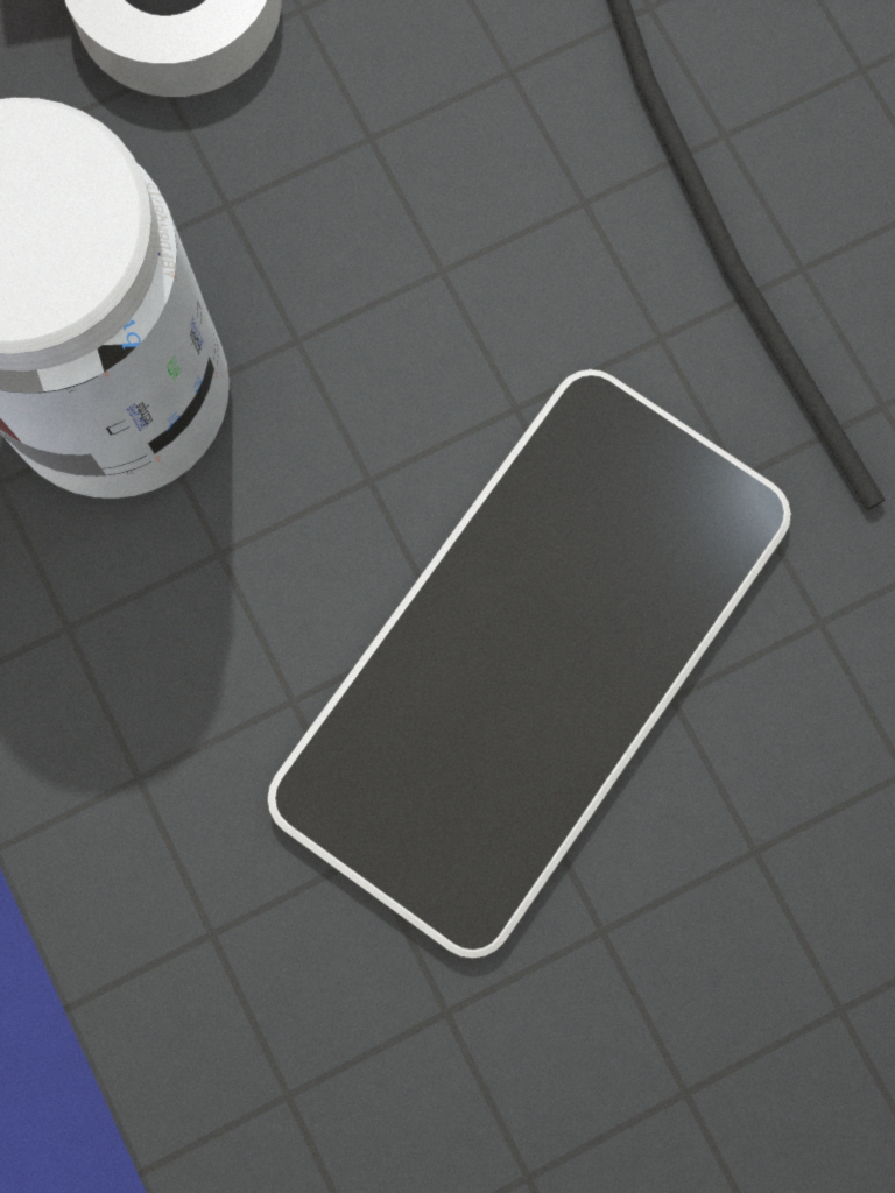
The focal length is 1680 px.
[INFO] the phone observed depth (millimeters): 440
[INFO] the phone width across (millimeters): 72
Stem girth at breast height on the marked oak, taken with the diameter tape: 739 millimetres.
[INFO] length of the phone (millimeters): 150
